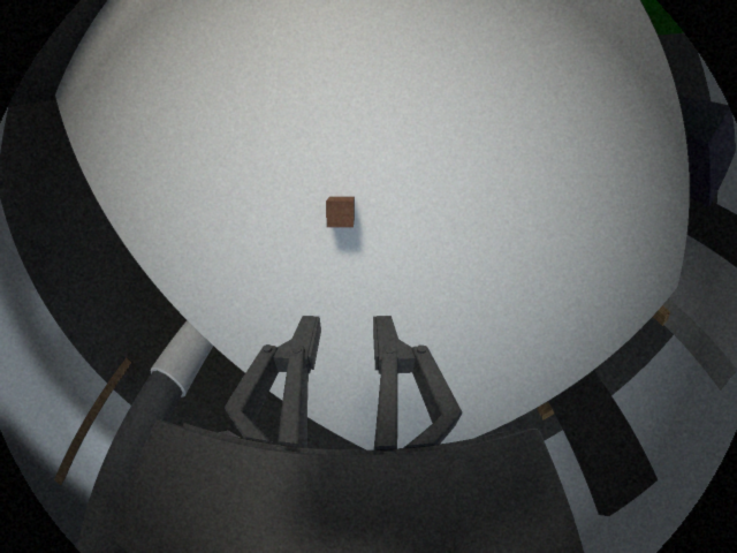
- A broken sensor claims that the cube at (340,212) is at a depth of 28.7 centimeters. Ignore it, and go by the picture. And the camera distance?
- 20.6 centimeters
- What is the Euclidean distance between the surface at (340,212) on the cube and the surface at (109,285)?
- 218.5 centimeters
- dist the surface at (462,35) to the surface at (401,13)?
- 6 centimeters
